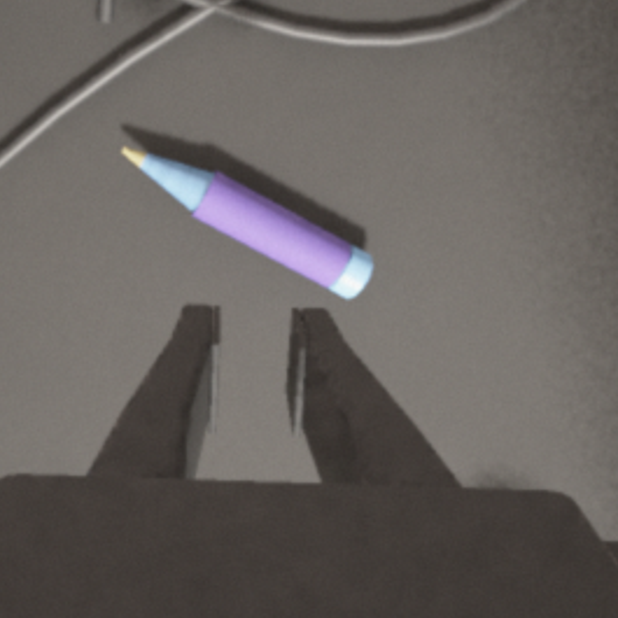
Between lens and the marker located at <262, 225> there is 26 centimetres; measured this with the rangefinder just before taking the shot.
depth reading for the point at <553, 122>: 27 centimetres.
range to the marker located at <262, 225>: 26 centimetres.
